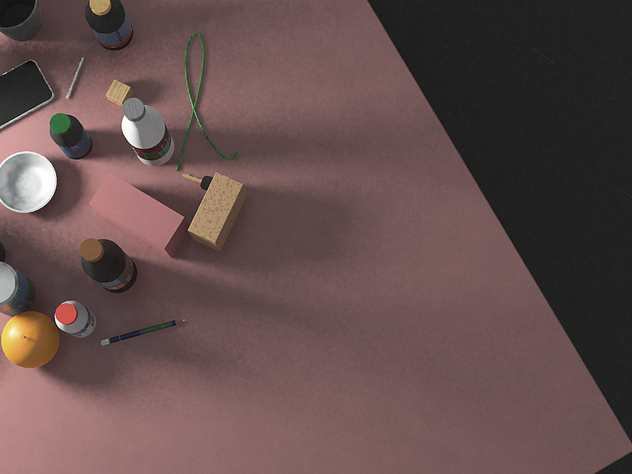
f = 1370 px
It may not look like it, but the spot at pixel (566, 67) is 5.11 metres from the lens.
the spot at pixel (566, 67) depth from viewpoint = 5.11 metres
